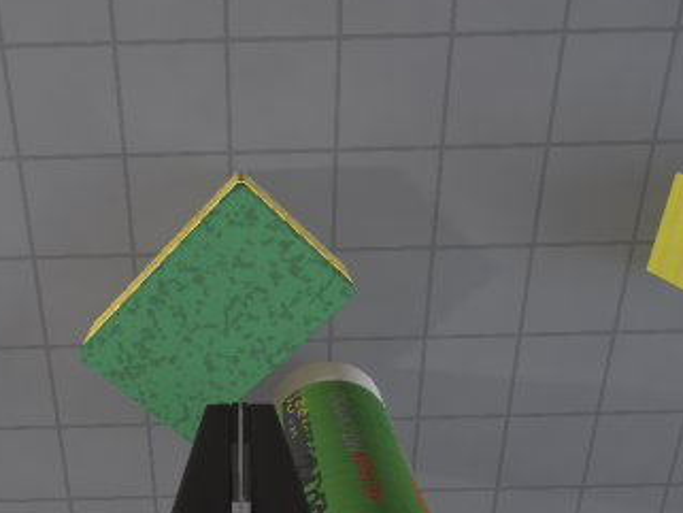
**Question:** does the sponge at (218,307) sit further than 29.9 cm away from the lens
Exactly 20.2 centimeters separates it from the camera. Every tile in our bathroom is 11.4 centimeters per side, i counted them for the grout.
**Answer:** No.

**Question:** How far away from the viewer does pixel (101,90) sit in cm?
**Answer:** 19.3 cm from the camera.

